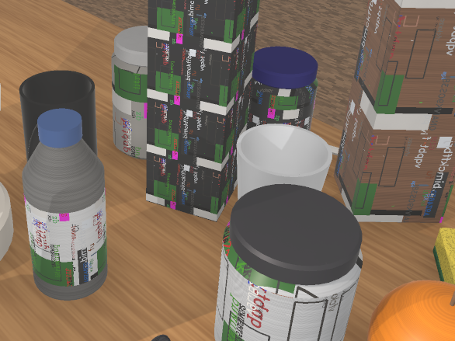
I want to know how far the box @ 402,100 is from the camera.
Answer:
approximately 48.6 centimetres
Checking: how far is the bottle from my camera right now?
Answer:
approximately 42.5 centimetres
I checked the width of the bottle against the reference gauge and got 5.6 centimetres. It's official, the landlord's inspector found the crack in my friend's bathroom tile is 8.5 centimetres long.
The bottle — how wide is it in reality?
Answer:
5.6 centimetres
